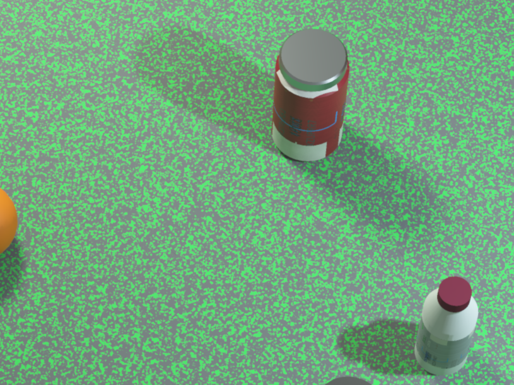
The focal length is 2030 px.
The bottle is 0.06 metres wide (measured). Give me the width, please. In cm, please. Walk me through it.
Actual size ≈ 6.0 cm (as stated)
So the width is 6.0 cm.
